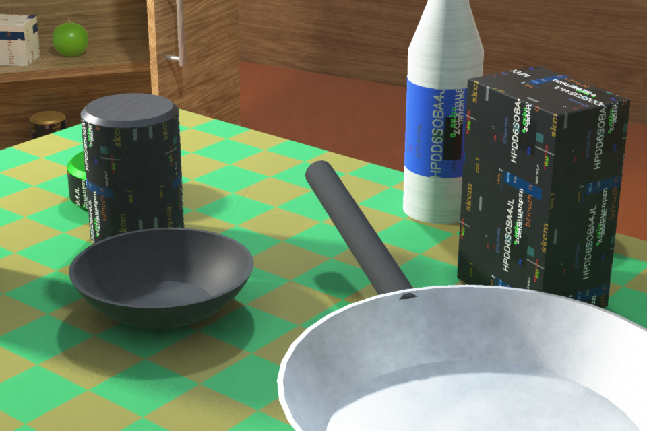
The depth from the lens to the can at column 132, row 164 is 0.899 m.
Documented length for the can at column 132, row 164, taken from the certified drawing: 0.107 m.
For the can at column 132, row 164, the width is 0.072 m.
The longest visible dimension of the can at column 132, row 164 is 0.107 m.
